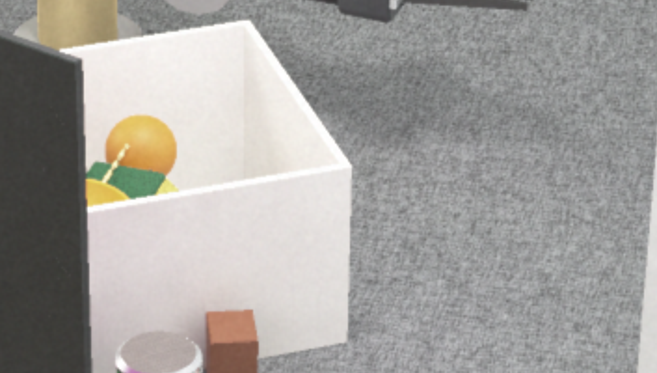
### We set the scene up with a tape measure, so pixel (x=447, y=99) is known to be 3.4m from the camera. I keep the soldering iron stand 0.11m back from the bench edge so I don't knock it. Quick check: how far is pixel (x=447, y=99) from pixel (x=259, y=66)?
0.37m

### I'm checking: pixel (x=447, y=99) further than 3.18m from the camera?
yes

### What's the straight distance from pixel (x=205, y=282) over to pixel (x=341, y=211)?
0.14m

